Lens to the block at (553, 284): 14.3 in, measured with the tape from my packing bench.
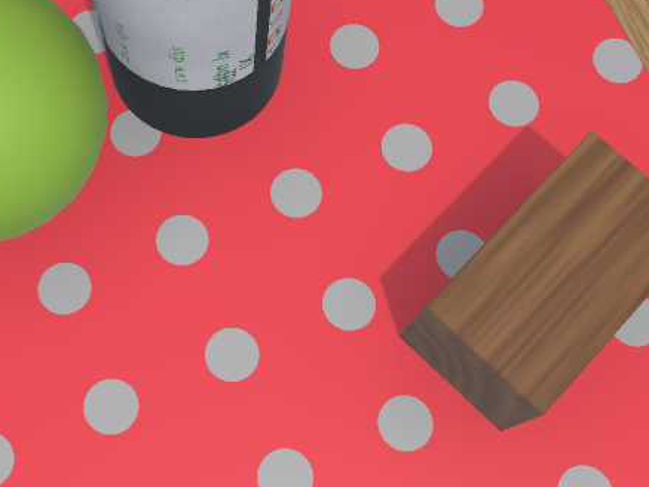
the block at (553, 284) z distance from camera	14.3 in
